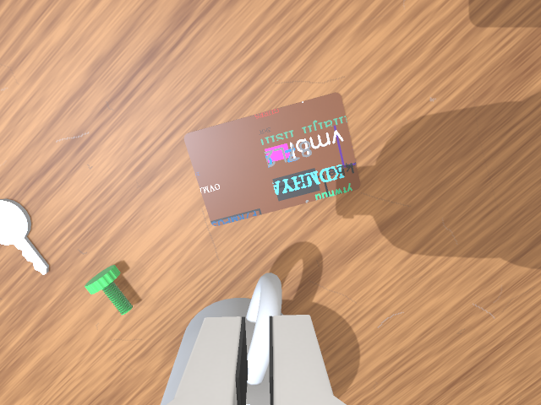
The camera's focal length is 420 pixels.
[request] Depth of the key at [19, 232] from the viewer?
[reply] 0.24 metres
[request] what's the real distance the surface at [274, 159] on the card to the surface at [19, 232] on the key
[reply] 0.15 metres
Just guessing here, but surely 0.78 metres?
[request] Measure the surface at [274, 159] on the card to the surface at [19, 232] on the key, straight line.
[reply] 0.15 metres
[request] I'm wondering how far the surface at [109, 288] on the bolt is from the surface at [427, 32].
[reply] 0.22 metres
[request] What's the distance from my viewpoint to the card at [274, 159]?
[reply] 0.23 metres
